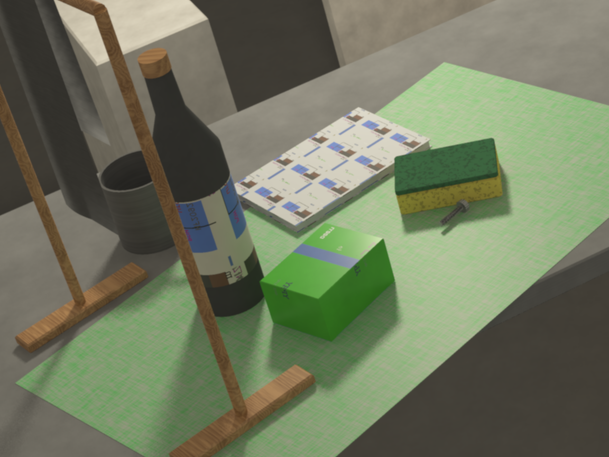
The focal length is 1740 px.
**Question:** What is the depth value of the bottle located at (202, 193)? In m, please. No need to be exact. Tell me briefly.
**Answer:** Somewhere near 1.8 m.

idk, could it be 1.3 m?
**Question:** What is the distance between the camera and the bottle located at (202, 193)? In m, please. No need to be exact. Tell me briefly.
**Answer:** 1.8 m or so.

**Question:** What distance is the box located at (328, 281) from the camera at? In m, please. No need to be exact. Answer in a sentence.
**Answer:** I'd estimate 1.8 m.

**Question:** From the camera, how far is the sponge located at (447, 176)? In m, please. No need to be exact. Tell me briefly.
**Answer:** About 1.9 m.

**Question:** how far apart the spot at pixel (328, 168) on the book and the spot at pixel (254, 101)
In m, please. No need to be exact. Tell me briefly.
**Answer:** approx 2.2 m

